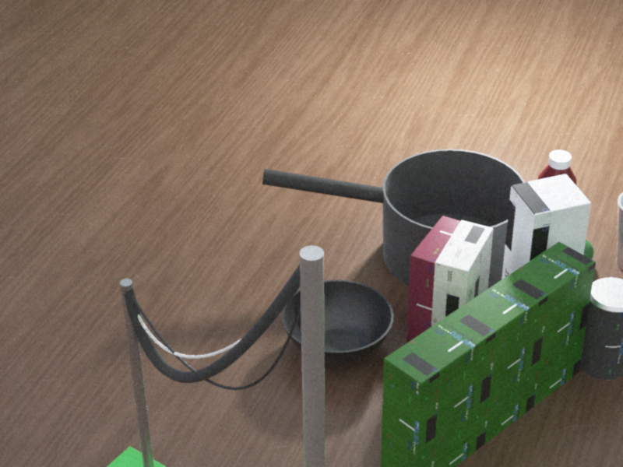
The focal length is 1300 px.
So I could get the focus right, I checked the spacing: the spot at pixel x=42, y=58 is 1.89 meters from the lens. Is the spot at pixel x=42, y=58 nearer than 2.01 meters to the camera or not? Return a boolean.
True
